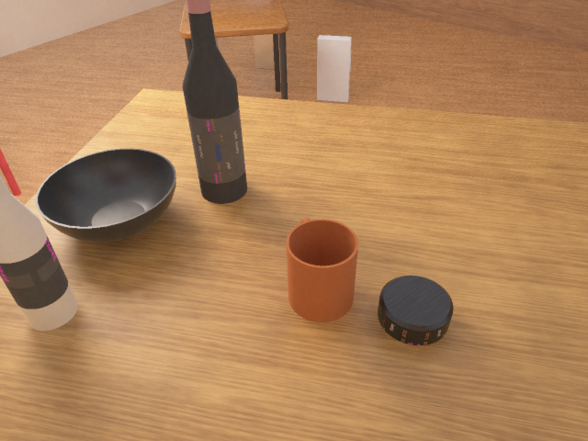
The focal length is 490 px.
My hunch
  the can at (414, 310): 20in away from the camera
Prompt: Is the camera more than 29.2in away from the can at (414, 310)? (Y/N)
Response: N

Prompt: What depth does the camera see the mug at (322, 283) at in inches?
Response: 21.5

